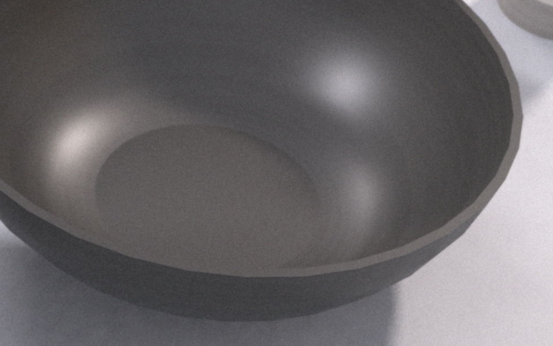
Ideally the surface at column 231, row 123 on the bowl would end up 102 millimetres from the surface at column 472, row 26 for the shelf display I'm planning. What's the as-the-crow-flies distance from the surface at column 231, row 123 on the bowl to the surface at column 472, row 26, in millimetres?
Straight line: 88 millimetres.
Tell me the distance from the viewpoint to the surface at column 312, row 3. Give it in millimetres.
Approximately 595 millimetres.
